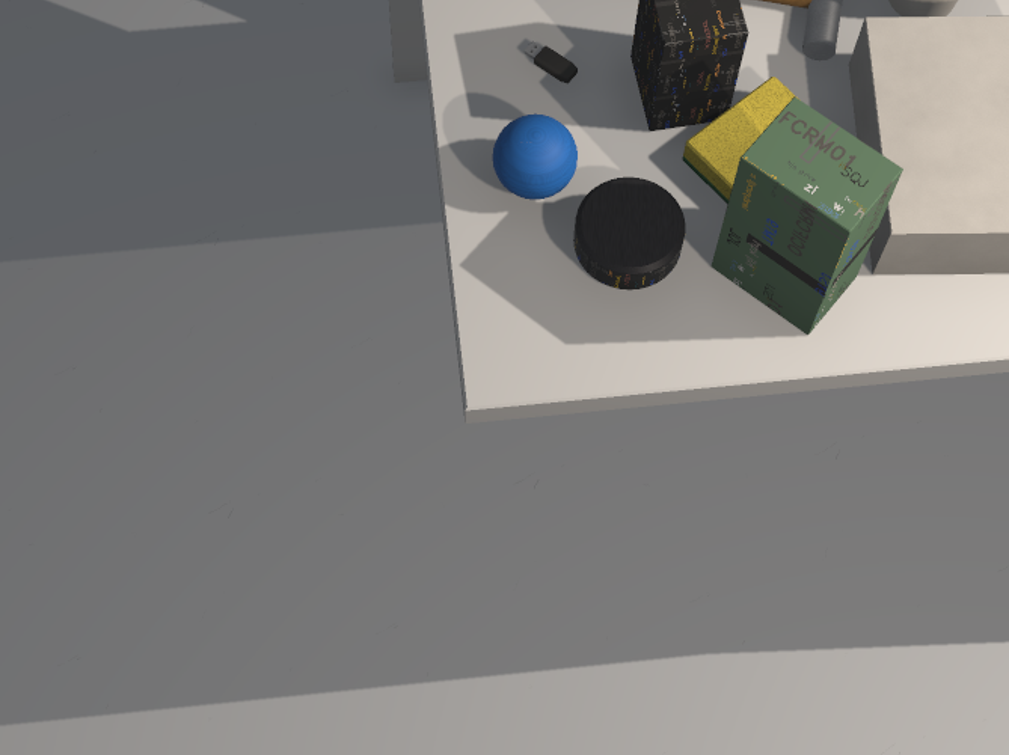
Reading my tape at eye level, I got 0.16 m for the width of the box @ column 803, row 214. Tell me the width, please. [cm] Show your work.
Actual size = 16.0 cm, as given
So the width is 16.0 cm.
